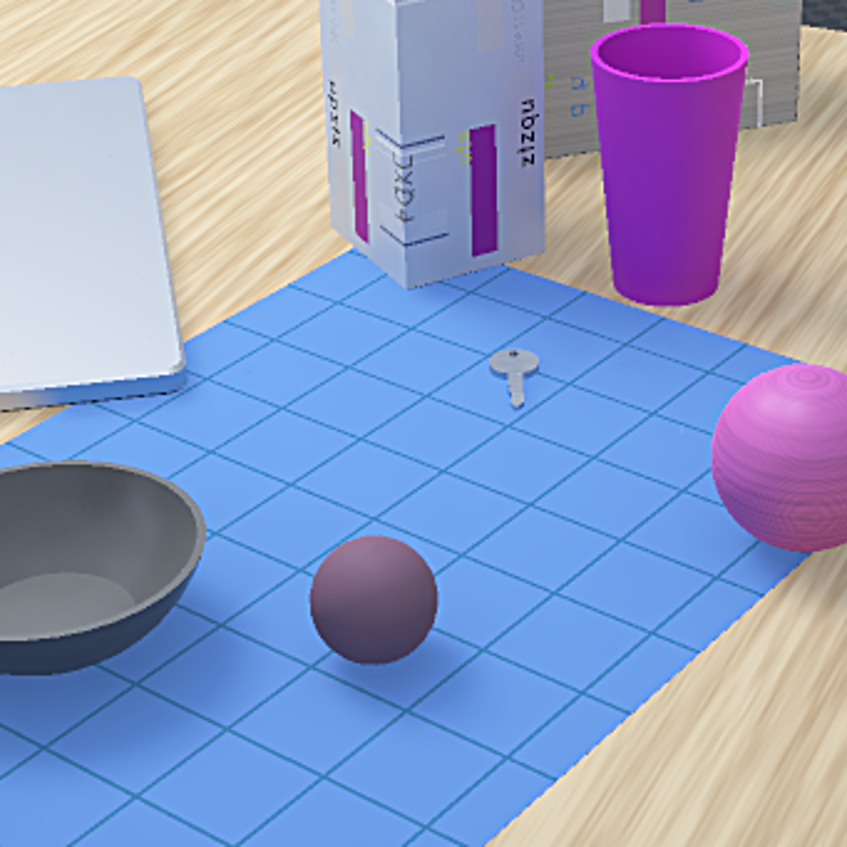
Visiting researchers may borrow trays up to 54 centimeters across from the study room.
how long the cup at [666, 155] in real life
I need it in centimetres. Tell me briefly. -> Along its longest axis, the cup at [666, 155] measures 12 centimeters.
